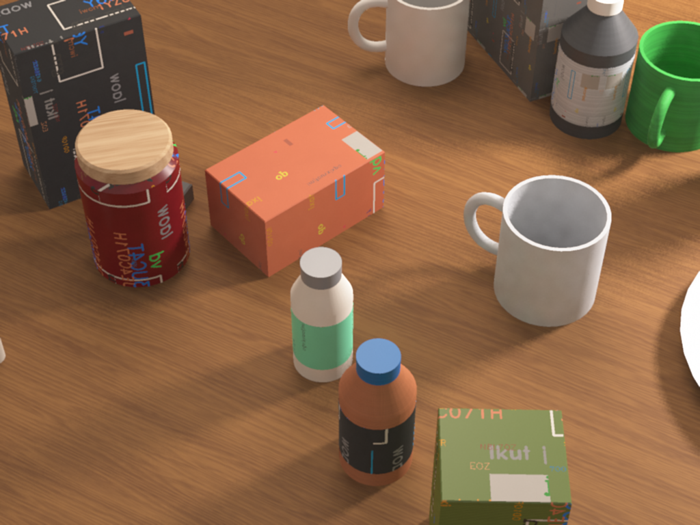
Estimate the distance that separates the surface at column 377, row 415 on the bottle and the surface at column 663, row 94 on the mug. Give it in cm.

43.1 centimeters

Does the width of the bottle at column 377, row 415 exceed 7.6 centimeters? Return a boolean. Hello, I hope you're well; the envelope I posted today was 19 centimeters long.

false

